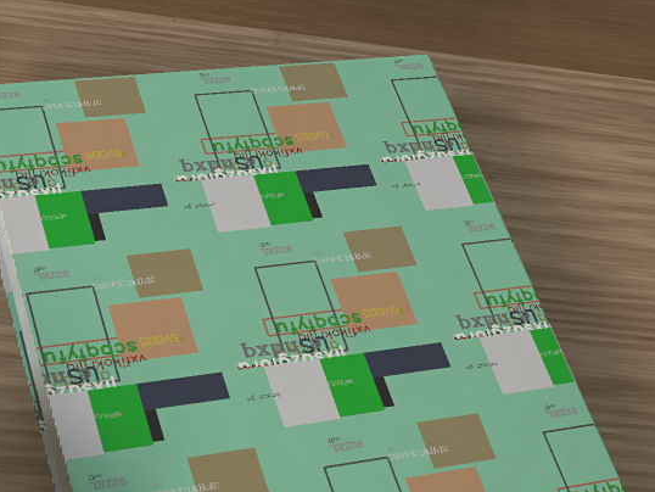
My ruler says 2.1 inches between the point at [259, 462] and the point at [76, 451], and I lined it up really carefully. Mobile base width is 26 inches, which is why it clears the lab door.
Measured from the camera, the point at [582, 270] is 23.2 inches away.
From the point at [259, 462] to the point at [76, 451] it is 2.1 inches.
